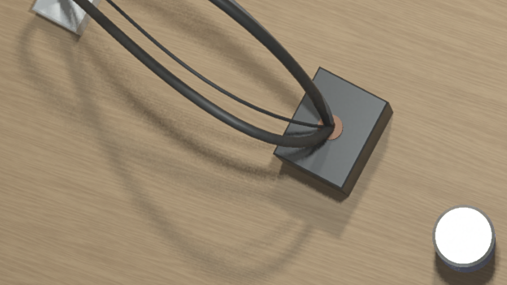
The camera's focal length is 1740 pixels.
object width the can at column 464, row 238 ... 7 cm
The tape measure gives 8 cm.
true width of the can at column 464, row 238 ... 8 cm
